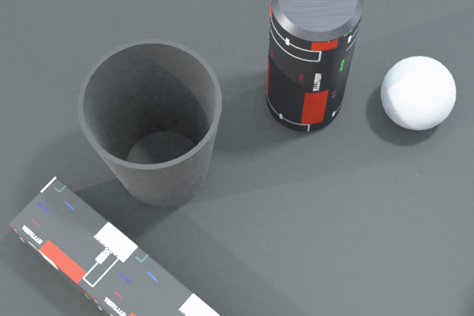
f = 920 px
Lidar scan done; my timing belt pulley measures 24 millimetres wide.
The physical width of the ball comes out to 48 millimetres.
